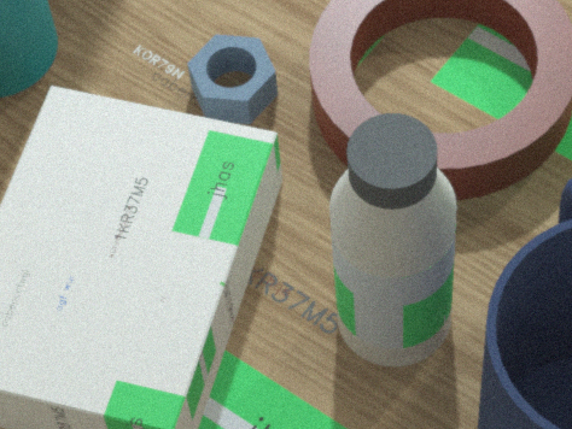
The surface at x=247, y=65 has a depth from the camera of 74.4 centimeters.
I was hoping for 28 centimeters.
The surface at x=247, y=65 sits 74.4 centimeters from the camera.
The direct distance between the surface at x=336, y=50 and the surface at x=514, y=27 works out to 7.7 centimeters.
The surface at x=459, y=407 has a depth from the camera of 66.3 centimeters.
